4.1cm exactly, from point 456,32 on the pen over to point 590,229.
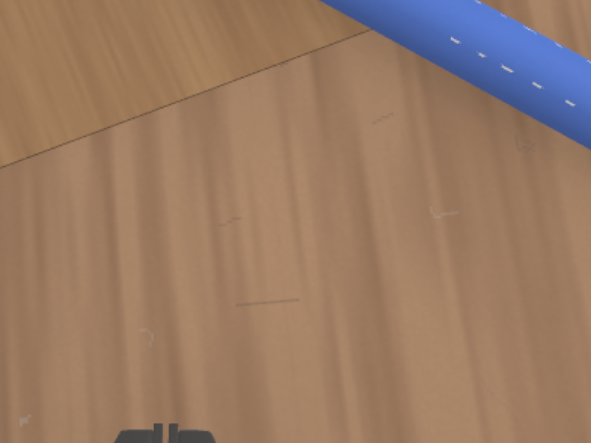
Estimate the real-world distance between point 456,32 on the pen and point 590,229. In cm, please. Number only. 4.1
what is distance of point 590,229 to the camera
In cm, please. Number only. 16.5
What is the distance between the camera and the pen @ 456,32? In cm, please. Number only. 15.8
